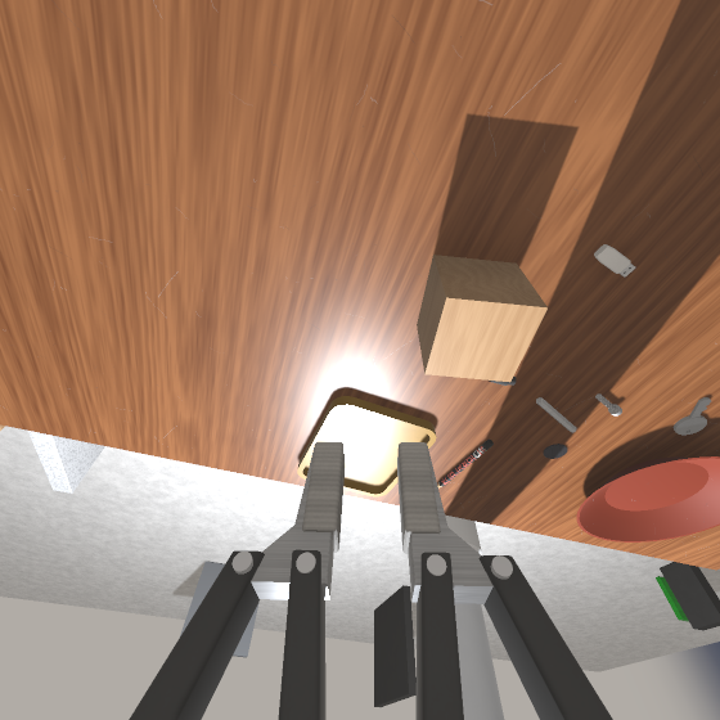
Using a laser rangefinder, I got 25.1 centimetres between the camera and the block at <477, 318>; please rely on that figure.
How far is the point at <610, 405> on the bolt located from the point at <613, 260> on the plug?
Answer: 18 centimetres
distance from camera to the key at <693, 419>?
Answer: 40.7 centimetres.
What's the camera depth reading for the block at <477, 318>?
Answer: According to the information above, 25.1 centimetres.
